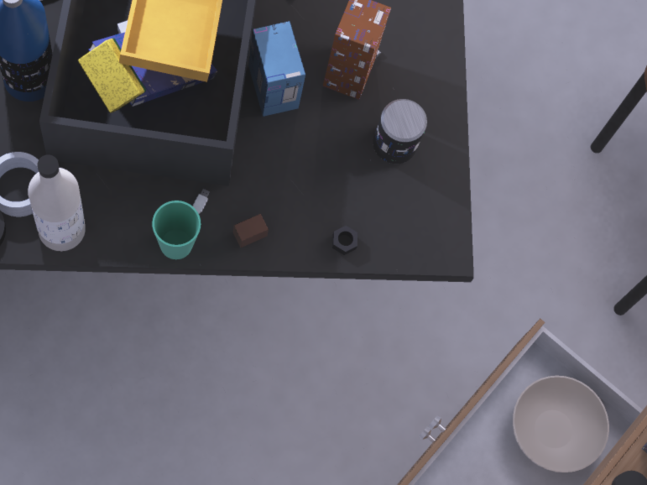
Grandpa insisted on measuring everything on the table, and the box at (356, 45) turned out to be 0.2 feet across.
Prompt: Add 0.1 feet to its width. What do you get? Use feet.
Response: Going by the figure you gave, it's 0.3 feet.

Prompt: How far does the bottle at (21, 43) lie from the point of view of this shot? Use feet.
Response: The depth is 6.7 feet.

